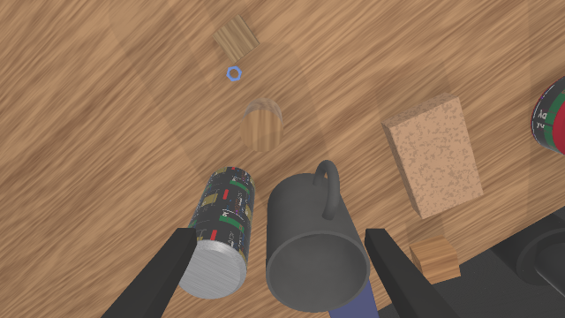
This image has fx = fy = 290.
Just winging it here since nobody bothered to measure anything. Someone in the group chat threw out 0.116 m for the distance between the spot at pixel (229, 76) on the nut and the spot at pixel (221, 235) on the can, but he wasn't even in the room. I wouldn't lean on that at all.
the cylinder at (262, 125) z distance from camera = 0.248 m
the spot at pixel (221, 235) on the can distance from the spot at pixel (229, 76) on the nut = 0.15 m
